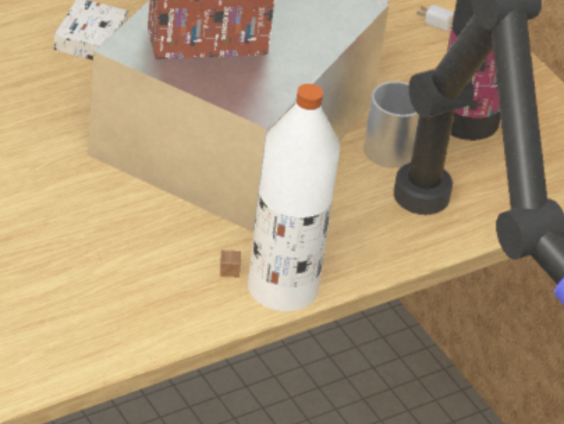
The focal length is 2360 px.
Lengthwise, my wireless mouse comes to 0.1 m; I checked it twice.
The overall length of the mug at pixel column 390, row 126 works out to 0.1 m.
